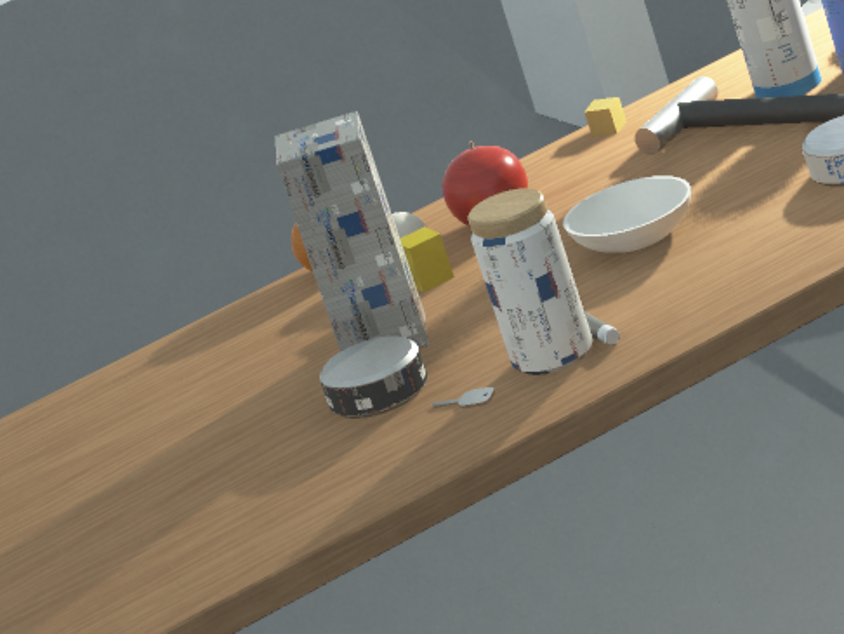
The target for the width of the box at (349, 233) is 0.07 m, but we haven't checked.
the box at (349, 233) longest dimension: 0.19 m
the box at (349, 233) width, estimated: 0.08 m
